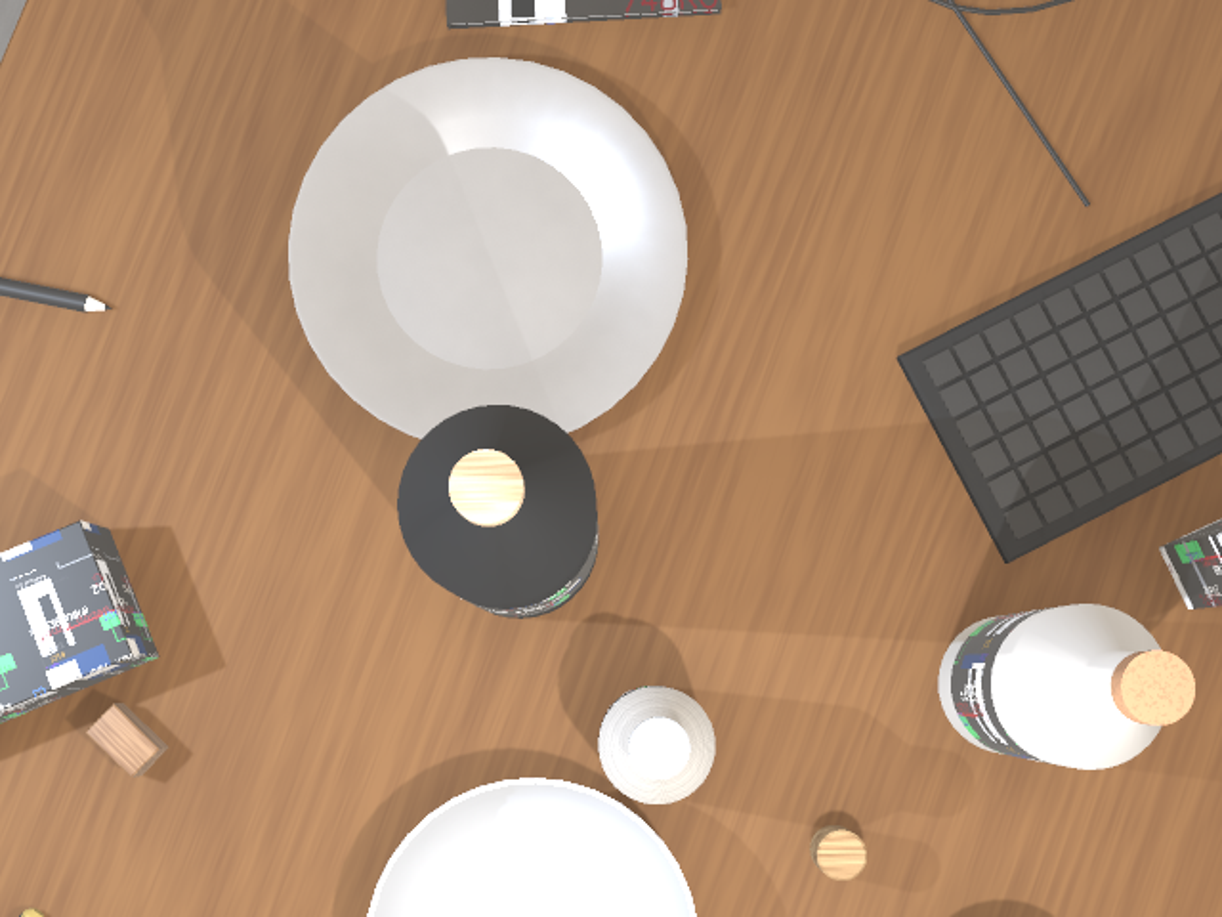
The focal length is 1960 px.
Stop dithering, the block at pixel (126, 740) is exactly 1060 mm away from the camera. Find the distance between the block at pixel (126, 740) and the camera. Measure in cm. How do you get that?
Depth = 106.0 cm (as stated)
Answer: 106.0 cm
